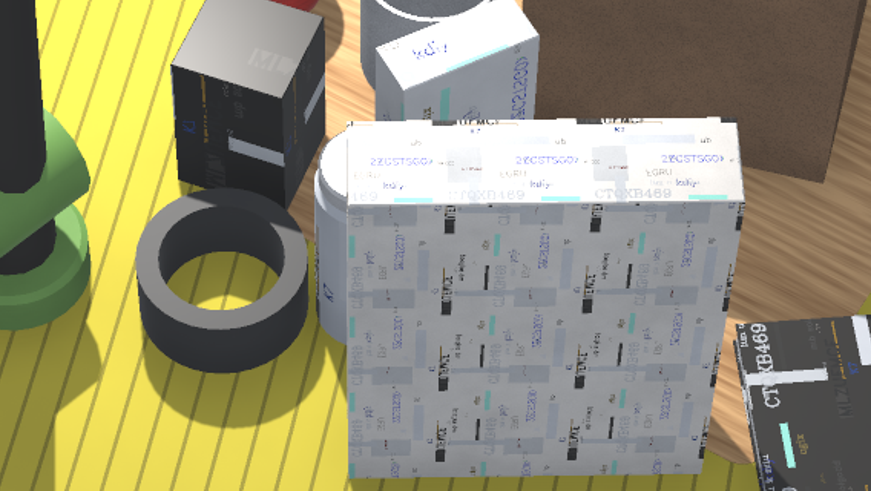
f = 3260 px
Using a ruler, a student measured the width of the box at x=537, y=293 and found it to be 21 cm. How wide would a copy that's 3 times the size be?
Going by the figure you gave, it's 63 cm.
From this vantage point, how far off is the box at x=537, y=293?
The depth is 179 cm.
